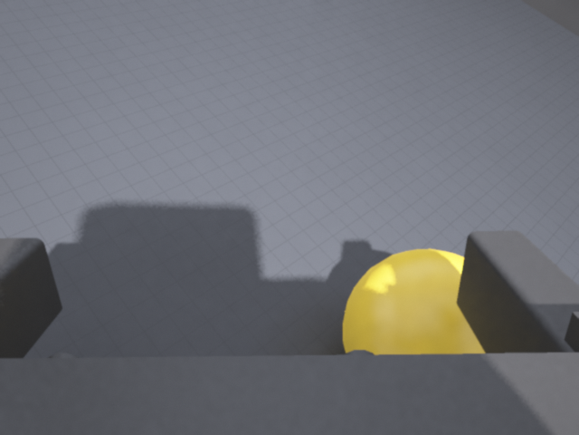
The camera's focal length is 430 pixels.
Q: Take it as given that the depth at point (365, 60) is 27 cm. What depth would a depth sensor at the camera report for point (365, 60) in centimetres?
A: 27 cm
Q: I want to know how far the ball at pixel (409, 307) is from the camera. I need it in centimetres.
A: Around 11.2 cm
